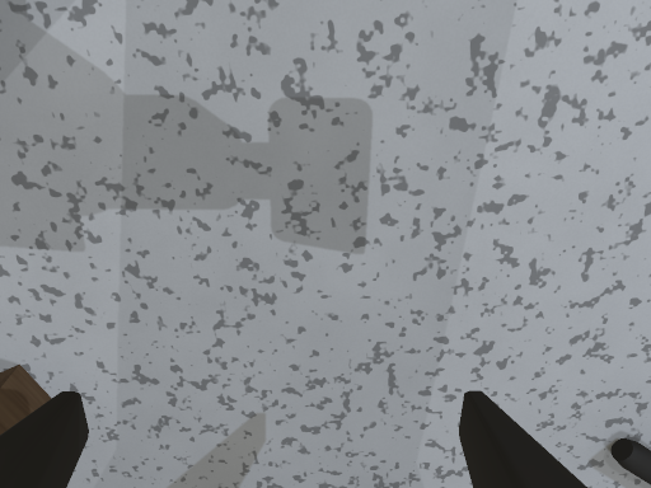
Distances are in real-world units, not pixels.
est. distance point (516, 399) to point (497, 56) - 14 centimetres
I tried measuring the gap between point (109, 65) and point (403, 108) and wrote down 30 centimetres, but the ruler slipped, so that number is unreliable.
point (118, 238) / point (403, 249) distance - 10 centimetres
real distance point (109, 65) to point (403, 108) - 9 centimetres
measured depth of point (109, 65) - 16 centimetres
